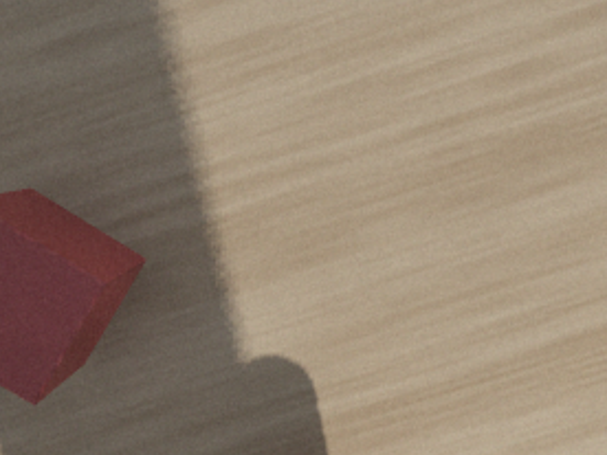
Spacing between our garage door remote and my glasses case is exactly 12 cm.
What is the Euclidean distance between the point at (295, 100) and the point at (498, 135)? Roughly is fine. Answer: around 6 cm
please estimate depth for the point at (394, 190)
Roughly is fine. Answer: around 25 cm
